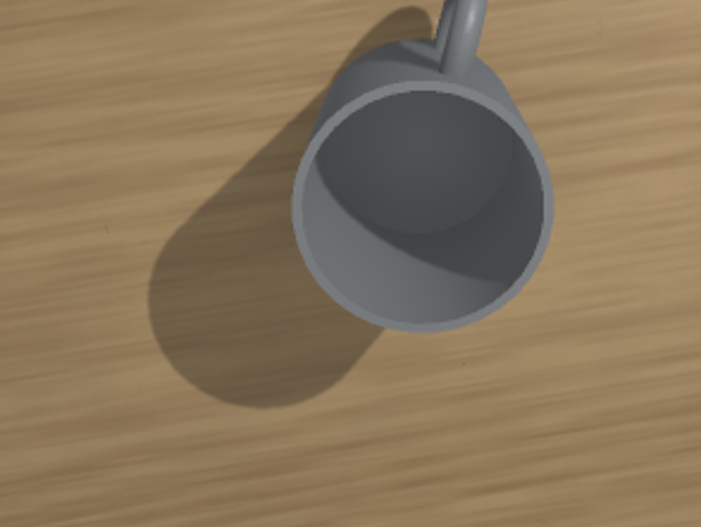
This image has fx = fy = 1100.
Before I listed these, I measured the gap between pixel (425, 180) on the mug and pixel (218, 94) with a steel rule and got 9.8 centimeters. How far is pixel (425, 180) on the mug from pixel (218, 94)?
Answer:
9.8 centimeters
